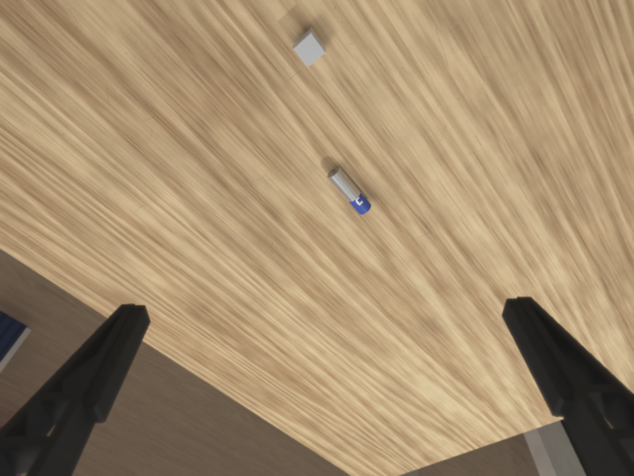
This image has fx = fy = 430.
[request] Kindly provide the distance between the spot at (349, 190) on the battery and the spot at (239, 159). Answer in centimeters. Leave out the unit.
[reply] 10
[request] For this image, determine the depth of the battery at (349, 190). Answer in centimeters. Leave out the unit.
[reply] 38
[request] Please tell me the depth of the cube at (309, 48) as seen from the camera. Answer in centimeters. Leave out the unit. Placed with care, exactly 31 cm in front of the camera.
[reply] 31
